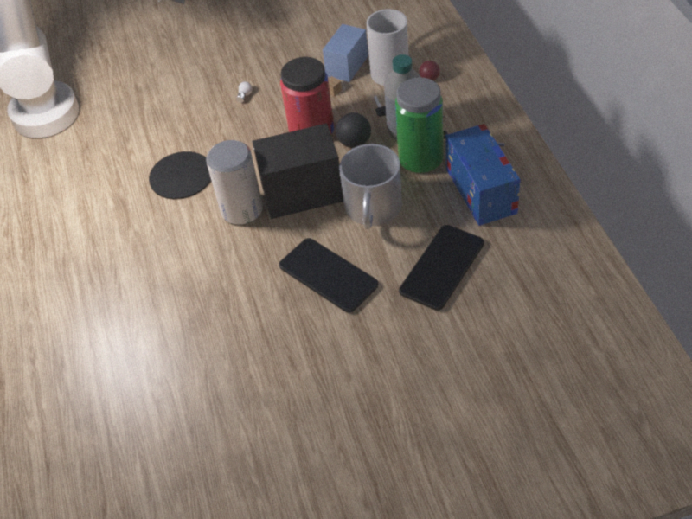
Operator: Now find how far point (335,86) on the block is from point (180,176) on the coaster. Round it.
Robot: Approximately 0.3 meters.
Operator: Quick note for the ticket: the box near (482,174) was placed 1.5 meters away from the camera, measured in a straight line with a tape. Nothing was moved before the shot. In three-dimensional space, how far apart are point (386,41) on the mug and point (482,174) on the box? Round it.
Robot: Approximately 0.3 meters.
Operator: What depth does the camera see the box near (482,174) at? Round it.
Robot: 1.5 meters.
